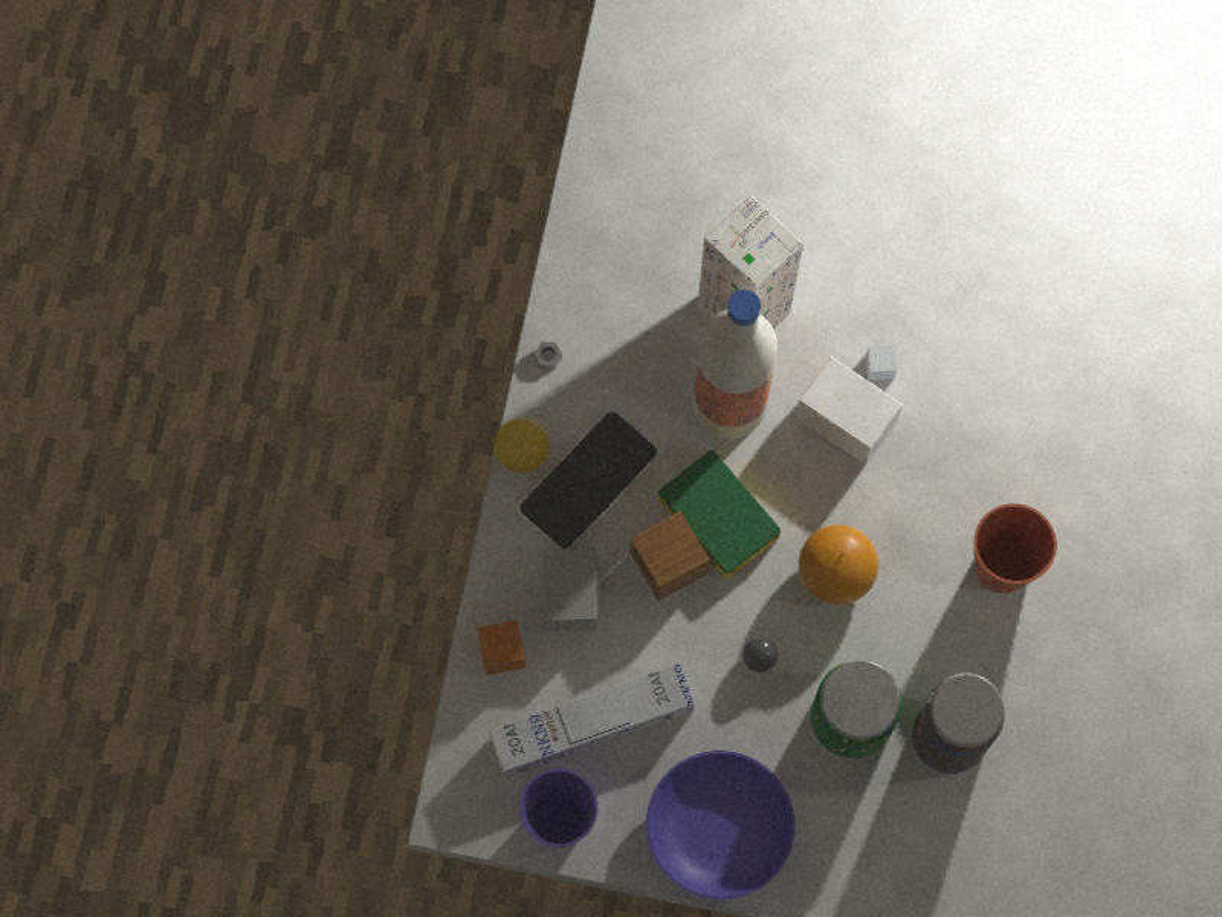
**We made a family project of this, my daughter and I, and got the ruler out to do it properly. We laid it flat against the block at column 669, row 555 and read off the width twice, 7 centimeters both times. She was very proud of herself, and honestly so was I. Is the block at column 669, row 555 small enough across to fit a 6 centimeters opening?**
No.

